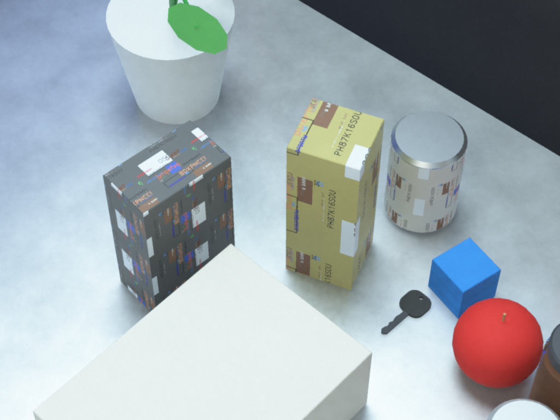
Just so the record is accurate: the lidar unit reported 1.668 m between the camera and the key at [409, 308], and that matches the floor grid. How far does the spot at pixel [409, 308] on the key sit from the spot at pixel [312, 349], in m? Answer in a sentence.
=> The straight-line distance between the spot at pixel [409, 308] on the key and the spot at pixel [312, 349] is 0.217 m.
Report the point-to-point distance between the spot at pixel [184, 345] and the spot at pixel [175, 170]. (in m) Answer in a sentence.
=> A string stretched from the spot at pixel [184, 345] to the spot at pixel [175, 170] would measure 0.205 m.
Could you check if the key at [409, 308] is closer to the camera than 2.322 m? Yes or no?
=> Yes
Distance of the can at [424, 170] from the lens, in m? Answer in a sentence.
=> The can at [424, 170] has a depth from the camera of 1.638 m.
